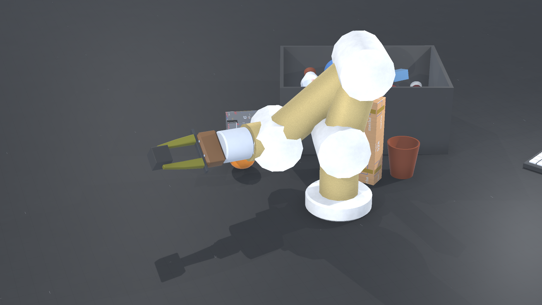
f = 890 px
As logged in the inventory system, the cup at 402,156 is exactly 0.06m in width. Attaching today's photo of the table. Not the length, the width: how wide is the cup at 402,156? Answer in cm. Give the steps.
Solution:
Real size ≈ 6.0 cm, as given
There's nothing to calculate: the width is 6.0 cm.
